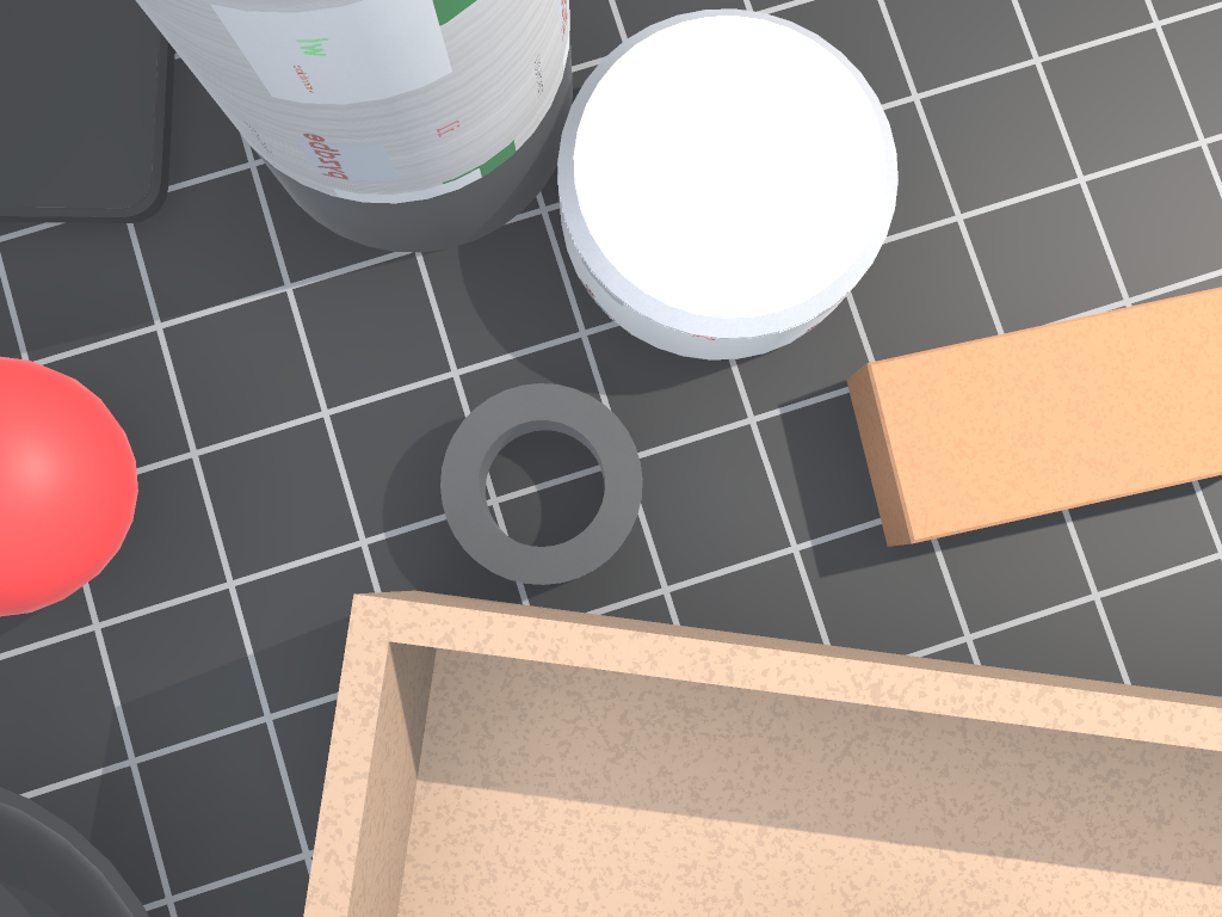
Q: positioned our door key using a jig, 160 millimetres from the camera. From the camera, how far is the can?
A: approx. 270 millimetres
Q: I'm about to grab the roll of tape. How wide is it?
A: approx. 50 millimetres
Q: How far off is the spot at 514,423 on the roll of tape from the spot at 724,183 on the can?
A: approx. 79 millimetres
